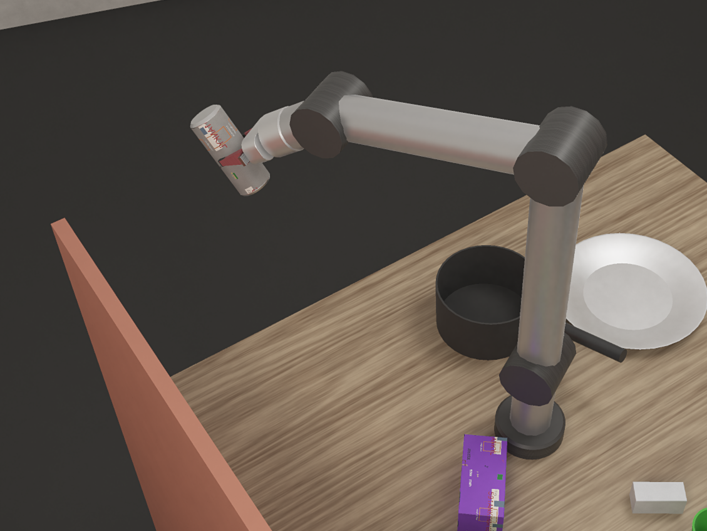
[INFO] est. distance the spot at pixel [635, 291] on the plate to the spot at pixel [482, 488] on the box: 51 centimetres
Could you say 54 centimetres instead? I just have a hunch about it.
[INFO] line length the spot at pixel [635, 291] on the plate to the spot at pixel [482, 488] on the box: 51 centimetres
